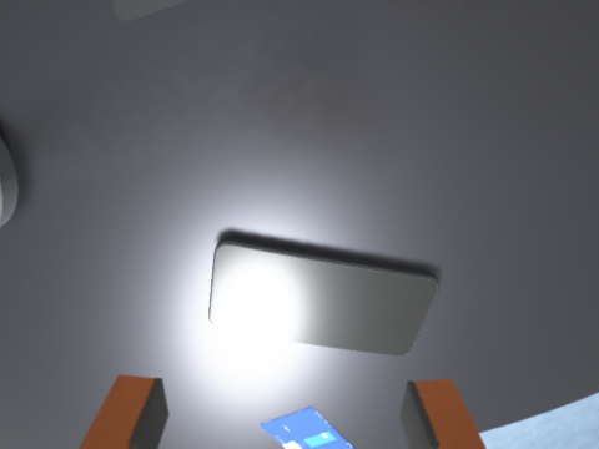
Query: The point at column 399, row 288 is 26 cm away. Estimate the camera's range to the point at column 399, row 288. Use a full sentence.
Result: The point at column 399, row 288 has a depth from the camera of 26 cm.
